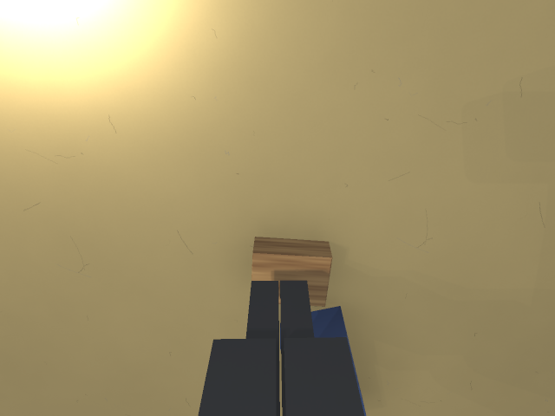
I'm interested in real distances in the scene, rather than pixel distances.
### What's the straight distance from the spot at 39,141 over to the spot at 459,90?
18.7 cm

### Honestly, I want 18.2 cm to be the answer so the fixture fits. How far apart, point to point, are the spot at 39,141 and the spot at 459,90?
18.7 cm

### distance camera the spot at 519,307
20.7 cm

